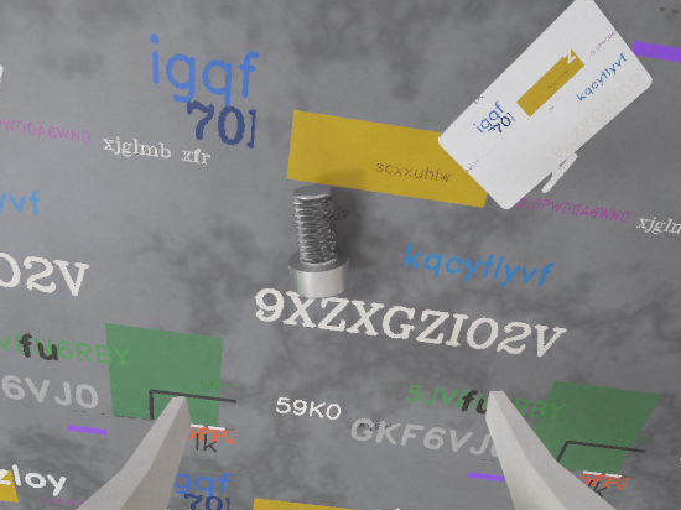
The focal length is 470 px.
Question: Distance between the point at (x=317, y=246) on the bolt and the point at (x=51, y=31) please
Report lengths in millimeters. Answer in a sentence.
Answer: The segment joining the point at (x=317, y=246) on the bolt and the point at (x=51, y=31) has a length of 154 millimetres.

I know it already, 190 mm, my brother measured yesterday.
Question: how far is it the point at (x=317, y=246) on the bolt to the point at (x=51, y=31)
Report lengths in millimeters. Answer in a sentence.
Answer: Measured point to point, the point at (x=317, y=246) on the bolt and the point at (x=51, y=31) are 190 millimetres apart.

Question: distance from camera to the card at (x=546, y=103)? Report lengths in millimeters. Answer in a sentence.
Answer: The card at (x=546, y=103) is at a depth of 273 millimetres.

